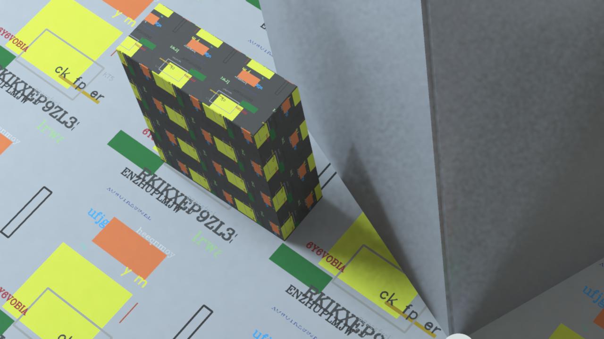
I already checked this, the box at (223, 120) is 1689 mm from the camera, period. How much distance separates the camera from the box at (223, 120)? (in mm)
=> The stated value is 1689 mm.
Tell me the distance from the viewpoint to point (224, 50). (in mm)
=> Depth: 1725 mm.
